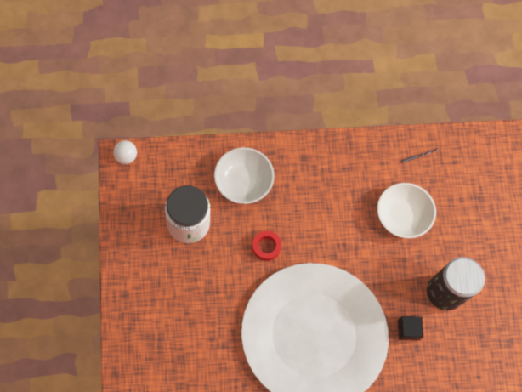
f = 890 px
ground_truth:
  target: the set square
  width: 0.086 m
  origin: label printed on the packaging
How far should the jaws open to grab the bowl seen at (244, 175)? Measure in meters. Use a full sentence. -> Measured across, the bowl seen at (244, 175) comes to 0.1 m.
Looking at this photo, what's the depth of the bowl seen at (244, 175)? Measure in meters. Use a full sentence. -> The distance from the camera to the bowl seen at (244, 175) is 1.63 m.
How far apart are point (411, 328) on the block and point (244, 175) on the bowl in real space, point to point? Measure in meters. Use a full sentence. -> In the real scene, point (411, 328) on the block and point (244, 175) on the bowl are separated by 0.4 m, point to point.
